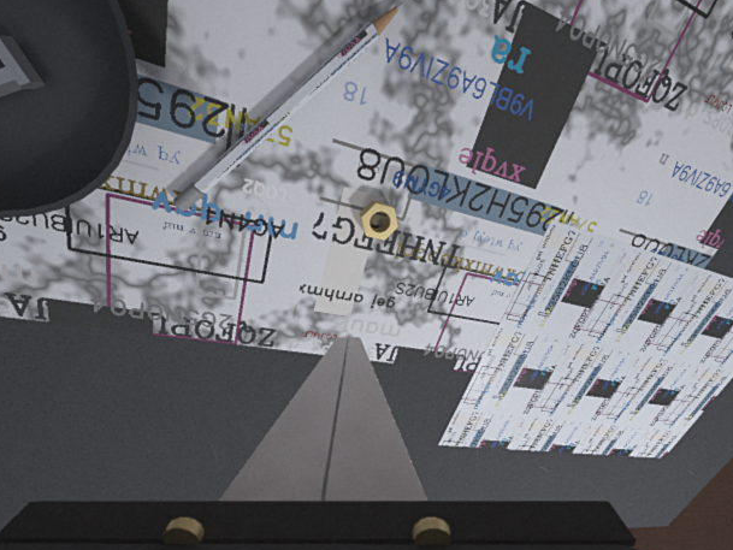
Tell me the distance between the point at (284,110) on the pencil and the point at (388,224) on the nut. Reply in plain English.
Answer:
About 3.1 in, straight-line.
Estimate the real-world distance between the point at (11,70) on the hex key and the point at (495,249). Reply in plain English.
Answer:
Roughly 9.9 in in a straight line.
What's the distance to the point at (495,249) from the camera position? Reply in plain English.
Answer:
Depth: 8.1 in.
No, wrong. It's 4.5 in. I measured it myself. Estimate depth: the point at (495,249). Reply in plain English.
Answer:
4.5 in, going by the figure you gave.
